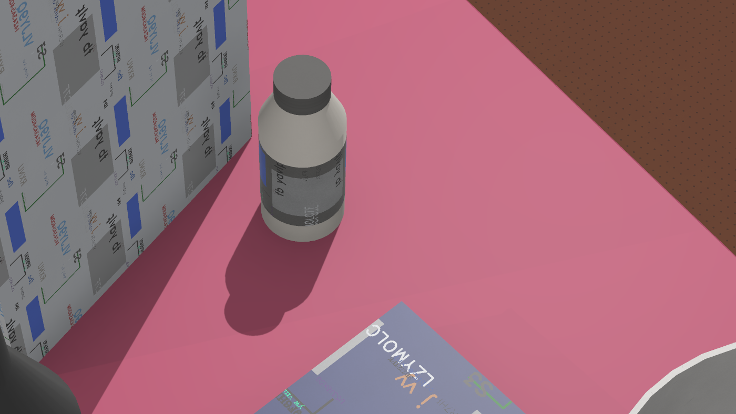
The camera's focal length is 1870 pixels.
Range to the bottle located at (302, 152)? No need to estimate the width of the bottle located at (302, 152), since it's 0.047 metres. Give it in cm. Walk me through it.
Physical span: about 4.7 cm (your figure)
Edges: (258, 148), (346, 148)
Apparent span = 346 - 258 = 88 px
Depth = focal length * physical span / apparent span = 1870 * 4.7 / 88 = 99.9 cm
